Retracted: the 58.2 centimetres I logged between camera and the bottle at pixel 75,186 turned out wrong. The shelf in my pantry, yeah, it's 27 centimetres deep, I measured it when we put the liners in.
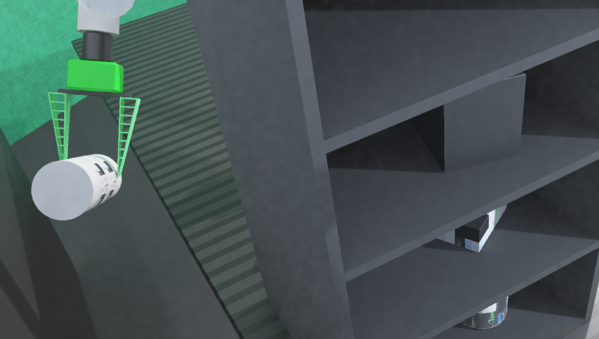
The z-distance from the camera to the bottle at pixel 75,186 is 77.3 centimetres.
